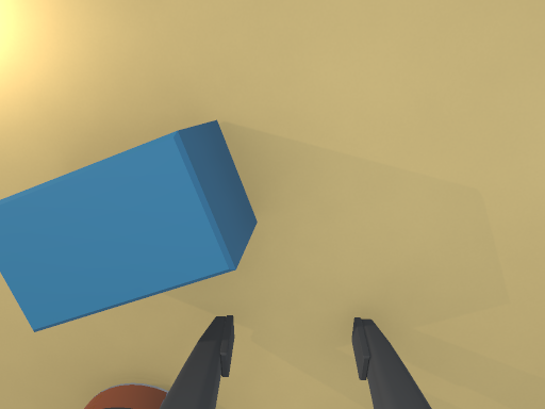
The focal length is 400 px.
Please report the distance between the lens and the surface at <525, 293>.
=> around 0.131 meters
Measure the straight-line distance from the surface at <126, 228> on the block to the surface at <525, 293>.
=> around 0.125 meters
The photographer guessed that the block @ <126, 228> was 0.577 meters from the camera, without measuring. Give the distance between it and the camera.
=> around 0.095 meters
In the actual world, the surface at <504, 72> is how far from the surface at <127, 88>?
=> around 0.112 meters
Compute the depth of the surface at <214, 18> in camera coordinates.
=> around 0.118 meters
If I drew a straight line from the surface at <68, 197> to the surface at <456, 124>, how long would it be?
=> around 0.108 meters
